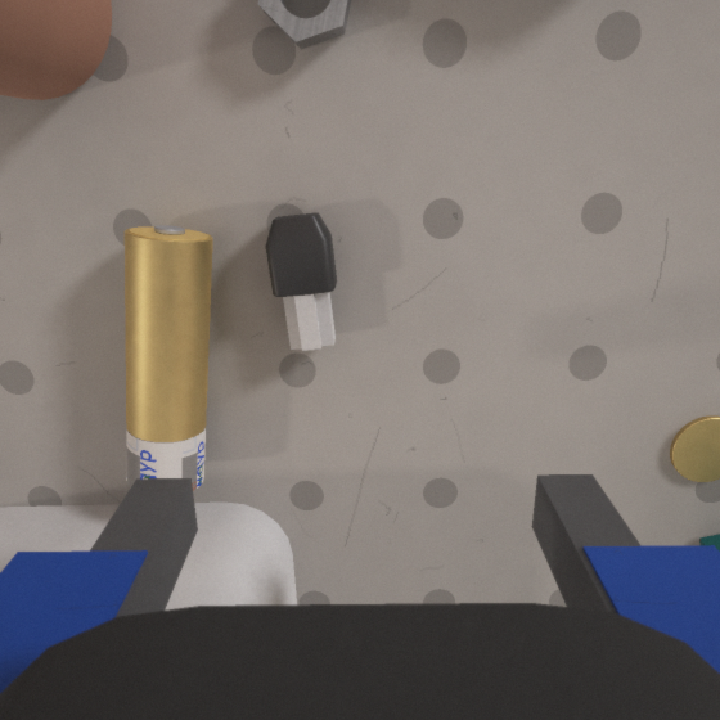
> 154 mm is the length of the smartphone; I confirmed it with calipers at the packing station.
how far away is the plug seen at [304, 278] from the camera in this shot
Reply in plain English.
That's 148 mm.
